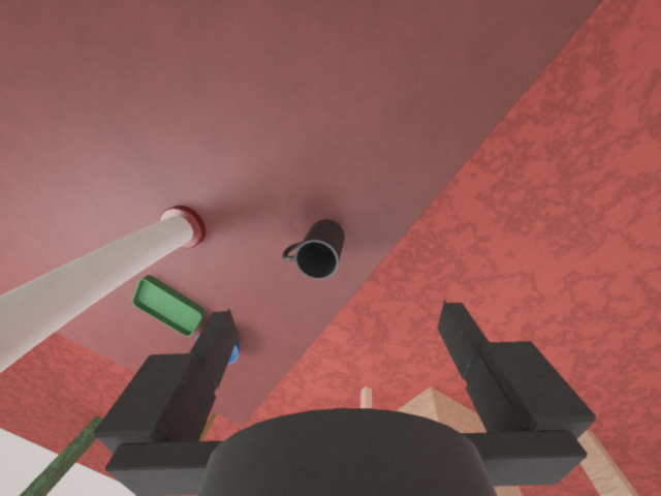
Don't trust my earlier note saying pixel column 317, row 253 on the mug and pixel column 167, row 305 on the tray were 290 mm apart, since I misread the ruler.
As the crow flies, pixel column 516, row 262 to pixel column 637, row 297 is 565 mm.
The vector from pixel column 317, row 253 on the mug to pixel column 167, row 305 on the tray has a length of 443 mm.
